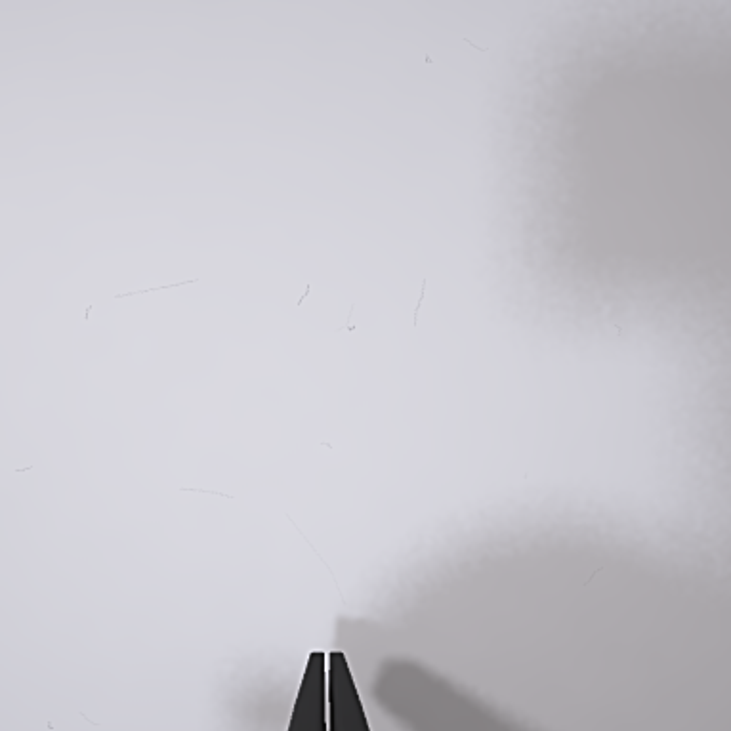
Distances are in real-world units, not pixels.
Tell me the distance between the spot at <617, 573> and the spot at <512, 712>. Roughly 3.4 cm in a straight line.
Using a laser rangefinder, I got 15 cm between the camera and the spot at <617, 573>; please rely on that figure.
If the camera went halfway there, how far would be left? That comes to 7.5 cm.
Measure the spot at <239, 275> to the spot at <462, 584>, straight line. Straight line: 7.8 cm.
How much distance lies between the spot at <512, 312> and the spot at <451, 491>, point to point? 3.8 cm
